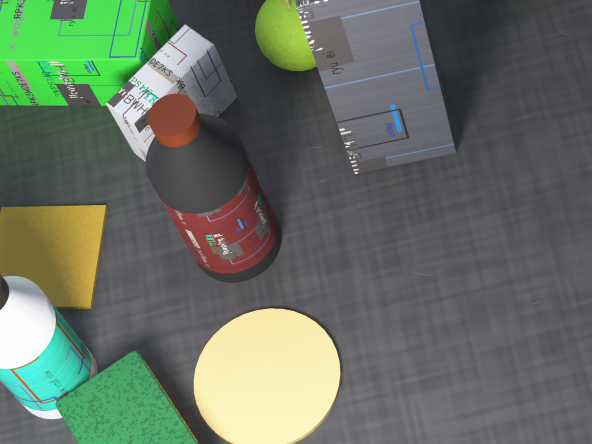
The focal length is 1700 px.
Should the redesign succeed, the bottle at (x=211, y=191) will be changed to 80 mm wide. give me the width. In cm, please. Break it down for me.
Distance from the camera ≈ 107.9 cm
Edge pixels: (166, 210), (251, 163)
Apparent size = √((251 - 166)² + (210 - 163)²) = 97 px
Physical size = distance from the camera × apparent size / focal length = 107.9 × 97 / 1700 = 6.2 cm
